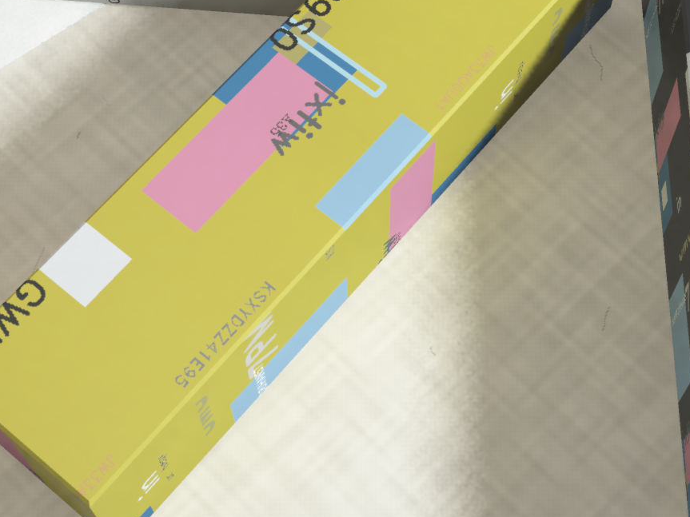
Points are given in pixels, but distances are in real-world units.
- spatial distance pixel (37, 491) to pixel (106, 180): 80 mm
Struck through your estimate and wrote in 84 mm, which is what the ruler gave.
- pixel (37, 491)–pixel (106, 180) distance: 84 mm
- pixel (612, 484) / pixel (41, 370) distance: 136 mm
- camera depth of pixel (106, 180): 387 mm
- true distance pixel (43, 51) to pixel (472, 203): 125 mm
